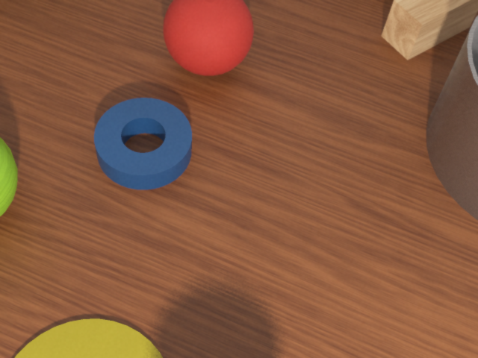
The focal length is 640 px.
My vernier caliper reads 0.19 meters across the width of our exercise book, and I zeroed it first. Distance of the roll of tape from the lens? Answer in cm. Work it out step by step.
Physical size ≈ 6.9 cm
Endpoints: (94, 143), (191, 143)
Apparent size = 191 − 94 = 97 px
Depth = focal length × physical size ÷ apparent size = 640 × 6.9 ÷ 97 = 45.5 cm
